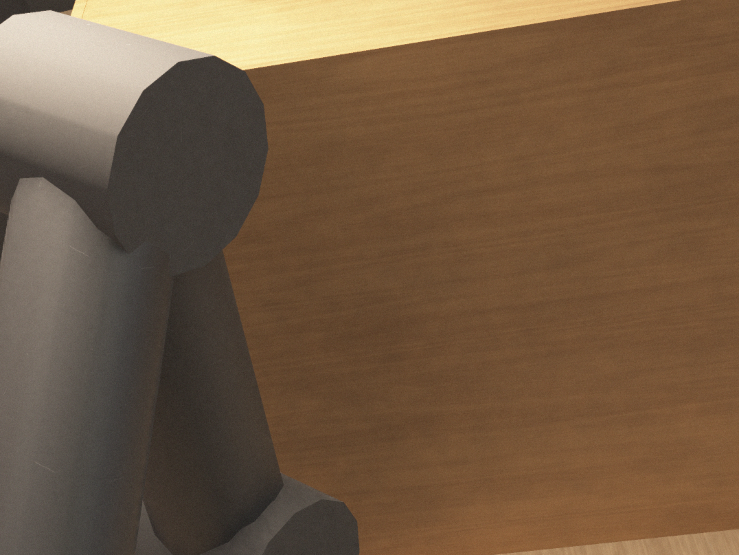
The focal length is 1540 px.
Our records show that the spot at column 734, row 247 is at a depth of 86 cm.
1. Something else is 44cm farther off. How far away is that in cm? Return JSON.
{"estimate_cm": 130}
